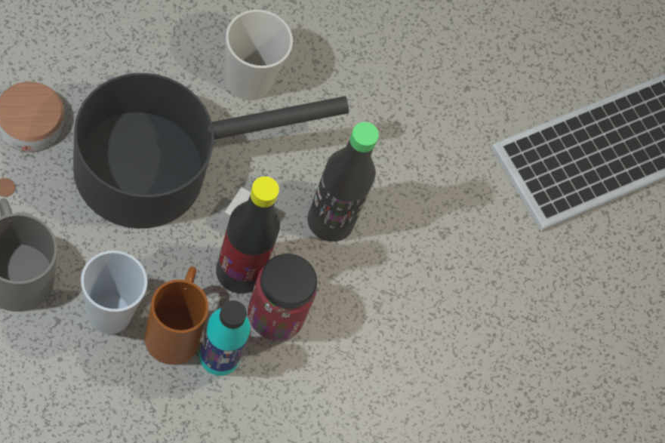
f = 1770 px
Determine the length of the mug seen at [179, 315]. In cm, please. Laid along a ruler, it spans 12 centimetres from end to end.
12 centimetres

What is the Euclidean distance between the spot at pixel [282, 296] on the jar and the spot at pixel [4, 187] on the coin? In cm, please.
41 centimetres

